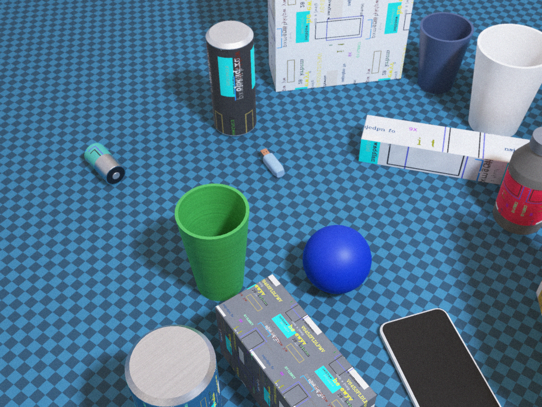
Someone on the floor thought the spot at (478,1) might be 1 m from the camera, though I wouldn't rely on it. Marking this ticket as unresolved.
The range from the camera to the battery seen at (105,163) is 0.76 m.
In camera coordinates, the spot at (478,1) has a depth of 1.02 m.
